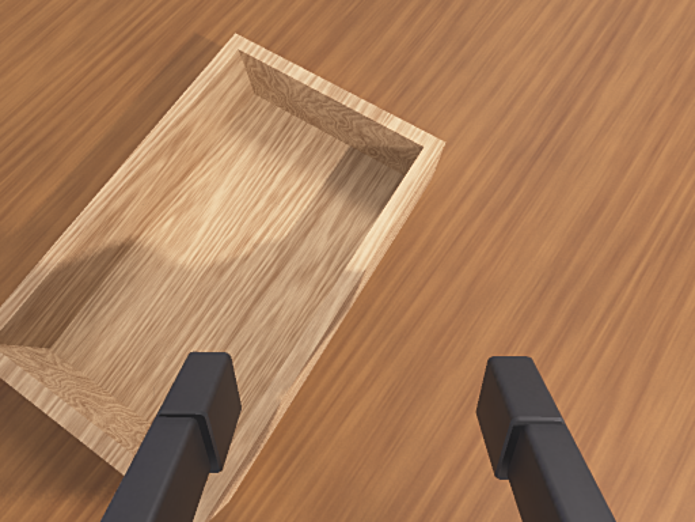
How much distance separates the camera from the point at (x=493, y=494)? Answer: Roughly 0.147 m.
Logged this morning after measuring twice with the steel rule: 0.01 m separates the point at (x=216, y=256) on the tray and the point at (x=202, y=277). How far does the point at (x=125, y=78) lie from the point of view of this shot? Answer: Roughly 0.187 m.
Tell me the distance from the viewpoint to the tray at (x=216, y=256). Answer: Roughly 0.16 m.
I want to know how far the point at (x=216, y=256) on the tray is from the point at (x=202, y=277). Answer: 0.01 m.
